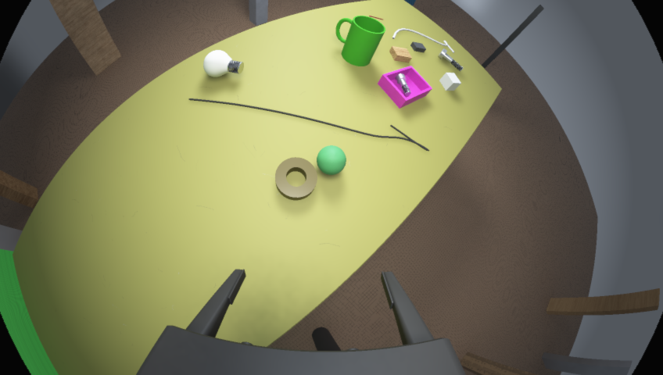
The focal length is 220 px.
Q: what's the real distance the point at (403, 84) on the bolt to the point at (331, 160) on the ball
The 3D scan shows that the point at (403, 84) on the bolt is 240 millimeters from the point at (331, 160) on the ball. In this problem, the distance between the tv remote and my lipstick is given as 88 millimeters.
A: 240 millimeters
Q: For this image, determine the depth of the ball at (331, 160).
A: 277 millimeters
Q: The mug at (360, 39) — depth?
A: 328 millimeters
